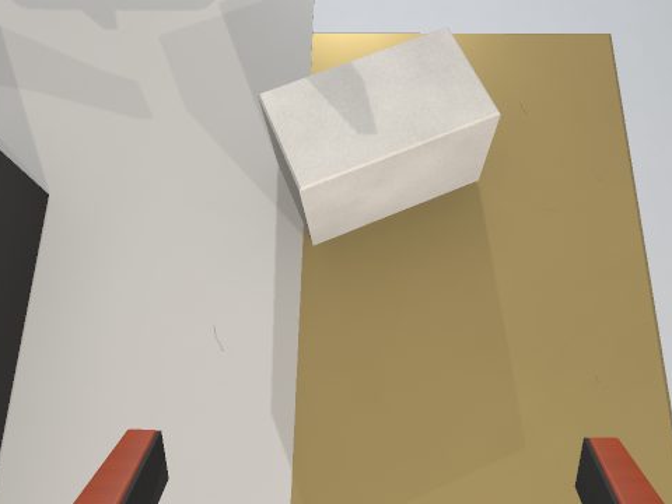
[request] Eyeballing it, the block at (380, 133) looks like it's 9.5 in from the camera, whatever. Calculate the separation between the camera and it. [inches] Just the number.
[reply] 7.5
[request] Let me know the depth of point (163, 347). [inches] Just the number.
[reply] 8.6
